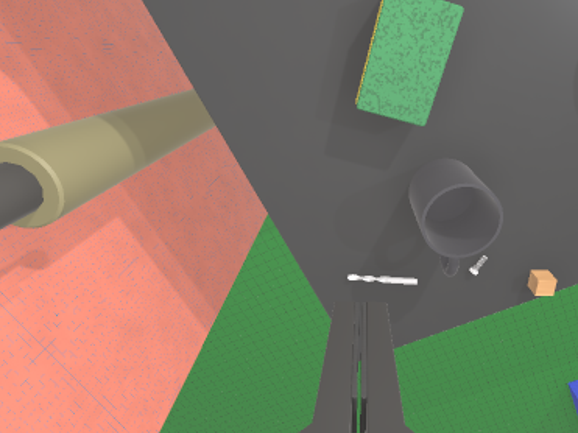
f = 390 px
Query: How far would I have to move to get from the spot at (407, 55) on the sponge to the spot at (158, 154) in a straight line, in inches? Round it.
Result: 17 in
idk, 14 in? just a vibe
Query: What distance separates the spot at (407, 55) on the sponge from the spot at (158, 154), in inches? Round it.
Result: 17 in
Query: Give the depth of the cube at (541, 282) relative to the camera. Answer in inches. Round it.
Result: 15 in
